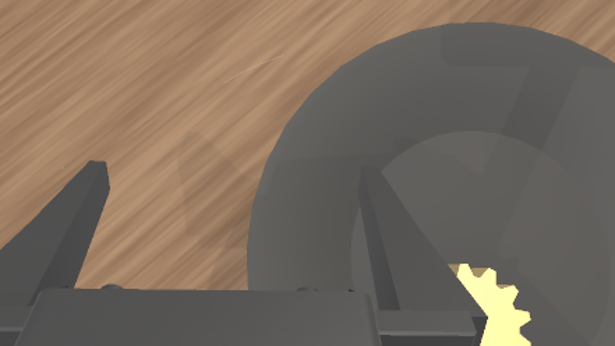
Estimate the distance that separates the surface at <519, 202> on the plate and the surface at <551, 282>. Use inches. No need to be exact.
1
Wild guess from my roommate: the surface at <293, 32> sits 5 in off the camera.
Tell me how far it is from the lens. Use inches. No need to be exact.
9
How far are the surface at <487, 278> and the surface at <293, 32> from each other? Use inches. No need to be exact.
4
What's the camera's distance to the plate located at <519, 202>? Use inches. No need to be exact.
8
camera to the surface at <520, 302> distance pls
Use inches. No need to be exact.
8
